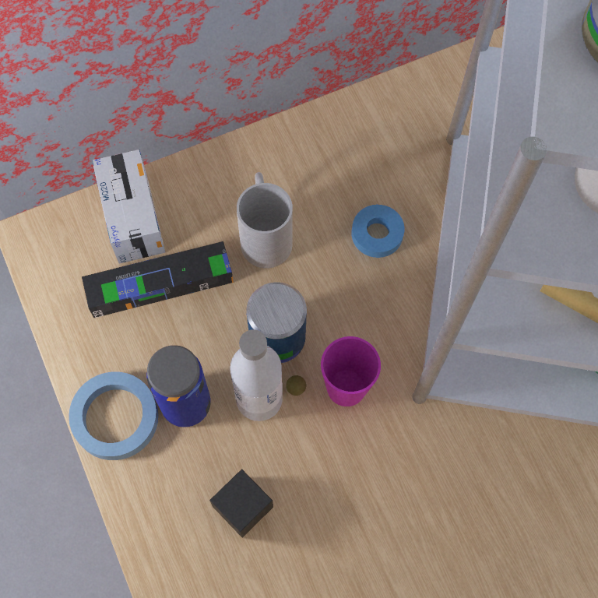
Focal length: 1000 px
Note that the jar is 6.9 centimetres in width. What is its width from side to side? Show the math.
Physical size = 6.9 cm (your figure)
No estimate is needed, so the answer is 6.9 cm.
